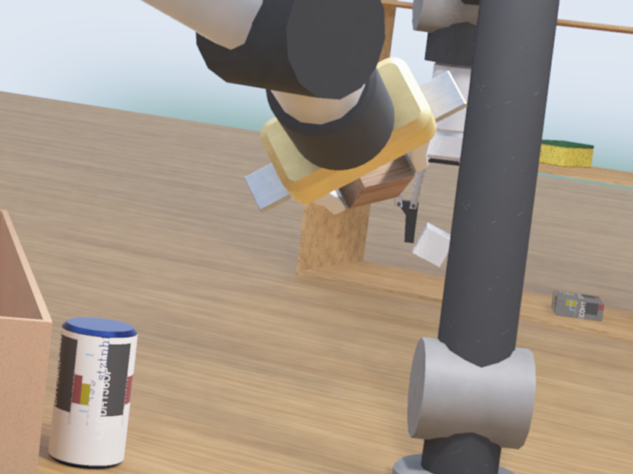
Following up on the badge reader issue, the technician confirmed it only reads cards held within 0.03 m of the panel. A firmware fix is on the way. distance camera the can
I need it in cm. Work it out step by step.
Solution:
True size ≈ 13.1 cm
Edges: (84, 468), (100, 318)
Size in the image = √((100 - 84)² + (468 - 318)²) = 151 px
Focal length ≈ 1680 px
Distance = focal length · true size / size in the image = 1680 · 13.1 / 151 = 145.7 cm
